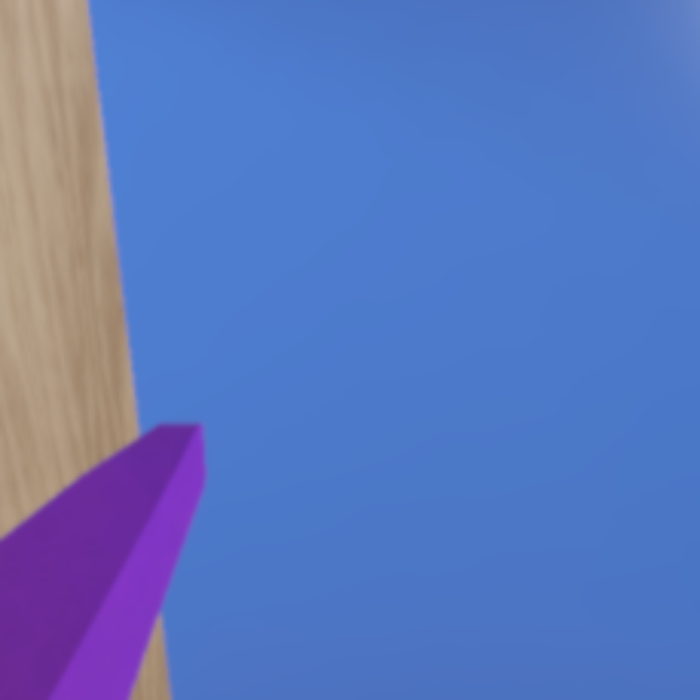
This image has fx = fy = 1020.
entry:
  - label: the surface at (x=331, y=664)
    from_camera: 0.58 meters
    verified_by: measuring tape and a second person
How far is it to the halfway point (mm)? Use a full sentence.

That would be 290 mm.

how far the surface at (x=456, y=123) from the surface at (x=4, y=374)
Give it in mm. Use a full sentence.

The straight-line distance between the surface at (x=456, y=123) and the surface at (x=4, y=374) is 1053 mm.

